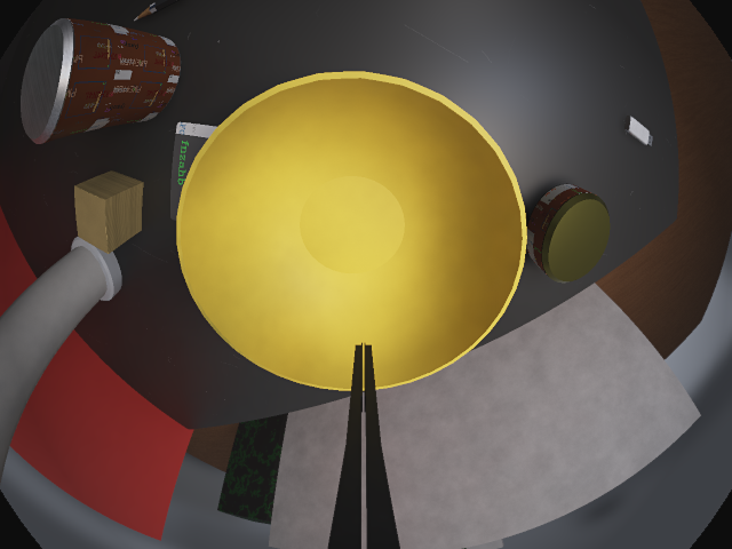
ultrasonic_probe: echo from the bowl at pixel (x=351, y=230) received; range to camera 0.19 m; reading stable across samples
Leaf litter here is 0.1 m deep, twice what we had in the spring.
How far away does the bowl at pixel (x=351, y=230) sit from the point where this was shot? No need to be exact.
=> 0.19 m
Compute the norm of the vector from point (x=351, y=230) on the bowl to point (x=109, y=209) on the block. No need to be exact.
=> 0.2 m
